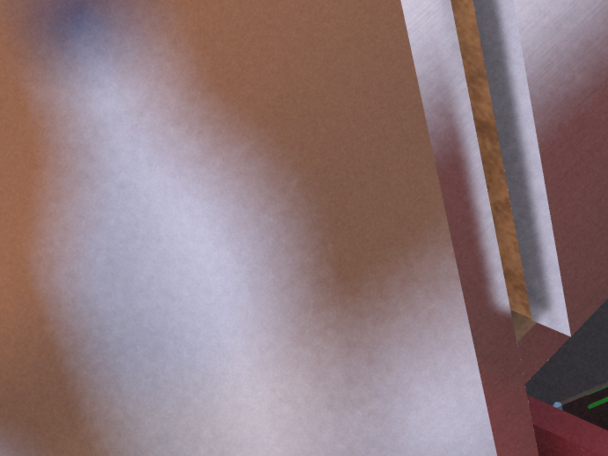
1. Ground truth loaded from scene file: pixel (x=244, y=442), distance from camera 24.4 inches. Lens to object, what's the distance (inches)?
24.4
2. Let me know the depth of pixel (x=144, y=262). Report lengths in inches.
23.3
